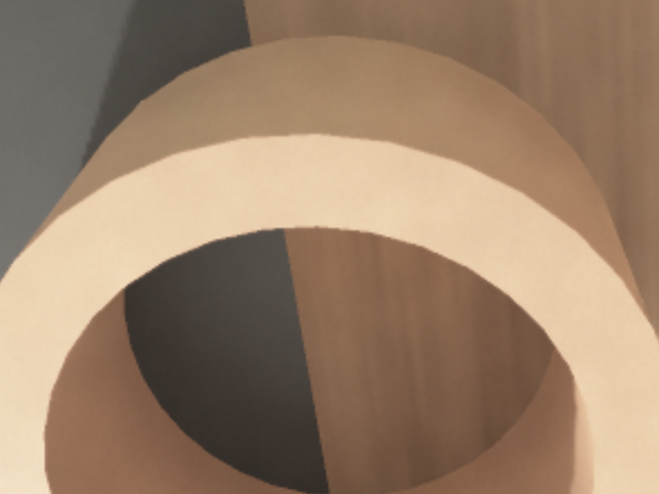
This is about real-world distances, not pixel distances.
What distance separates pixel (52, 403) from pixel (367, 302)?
Approximately 6.2 centimetres.
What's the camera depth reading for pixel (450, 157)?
Approximately 14.1 centimetres.
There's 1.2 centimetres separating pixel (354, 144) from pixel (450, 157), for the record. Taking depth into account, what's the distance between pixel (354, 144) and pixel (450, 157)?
1.2 centimetres.
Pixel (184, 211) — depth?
Approximately 14.9 centimetres.
